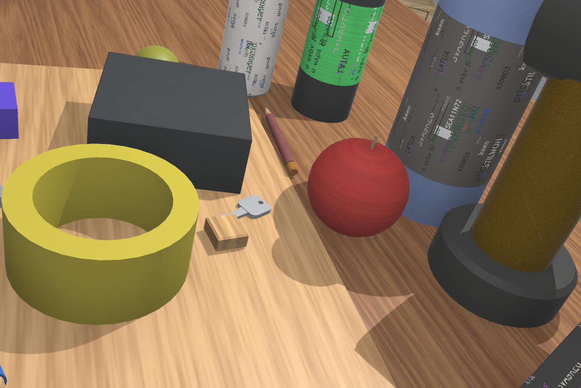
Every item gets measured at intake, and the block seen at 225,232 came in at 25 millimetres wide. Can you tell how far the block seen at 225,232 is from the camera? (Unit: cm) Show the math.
True size: about 2.5 cm (your figure)
Endpoints: (207, 235), (244, 229)
Size in the image = sqrt((244 - 207)^2 + (235 - 229)^2) = 37 px
Focal length: about 610 px
Distance from the camera = focal length * true size / size in the image = 610 * 2.5 / 37 = 41.2 cm
